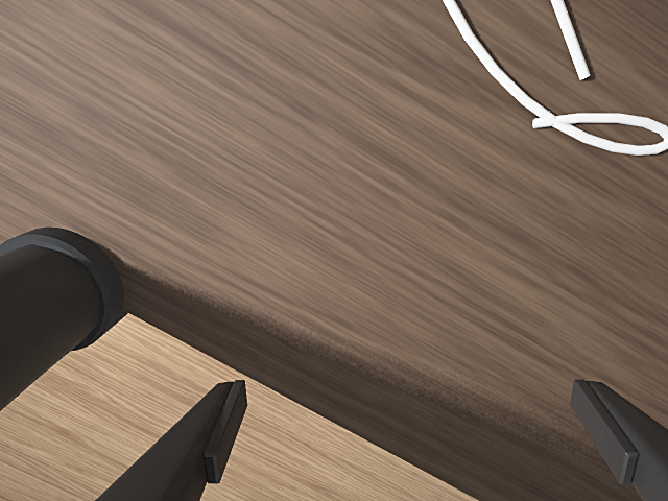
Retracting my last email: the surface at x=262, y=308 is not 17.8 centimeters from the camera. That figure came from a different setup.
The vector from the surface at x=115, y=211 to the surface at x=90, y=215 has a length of 1.9 centimeters.
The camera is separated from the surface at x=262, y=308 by 34.4 centimeters.
